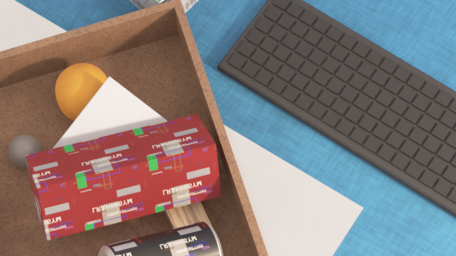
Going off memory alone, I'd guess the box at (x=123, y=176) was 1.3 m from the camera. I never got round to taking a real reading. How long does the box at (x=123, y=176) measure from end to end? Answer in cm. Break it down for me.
Distance from the camera: about 153.8 cm
Edge pixels: (33, 198), (216, 152)
Apparent span = sqrt((216 - 33)^2 + (198 - 152)^2) = 189 px
Focal length: about 1410 px
Real span = distance from the camera * apparent span / focal length = 153.8 * 189 / 1410 = 20.6 cm
